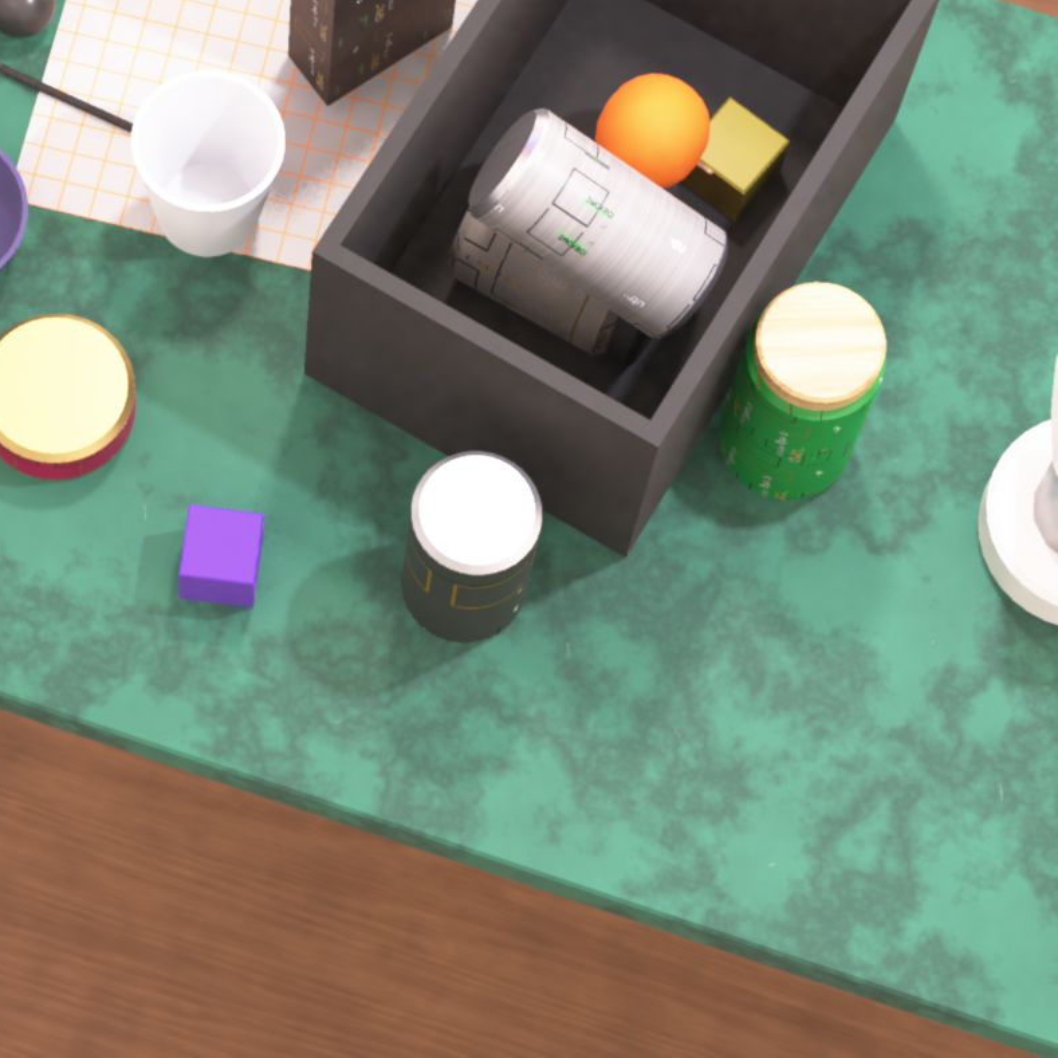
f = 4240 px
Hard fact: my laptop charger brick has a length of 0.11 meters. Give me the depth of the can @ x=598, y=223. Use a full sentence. The camera sees the can @ x=598, y=223 at a depth of 2.13 meters.
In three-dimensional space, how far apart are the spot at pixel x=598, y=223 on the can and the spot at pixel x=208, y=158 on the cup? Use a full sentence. As the crow flies, the spot at pixel x=598, y=223 on the can to the spot at pixel x=208, y=158 on the cup is 0.27 meters.
